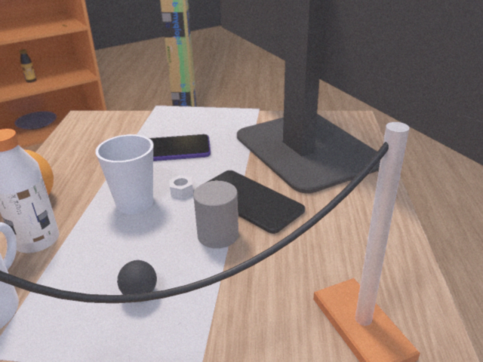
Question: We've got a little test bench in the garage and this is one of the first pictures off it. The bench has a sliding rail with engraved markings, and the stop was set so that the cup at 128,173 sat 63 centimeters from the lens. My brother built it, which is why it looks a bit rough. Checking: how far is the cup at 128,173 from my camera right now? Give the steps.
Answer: Depth ~ 63.0 cm (from the question)
So the depth is 63.0 cm.
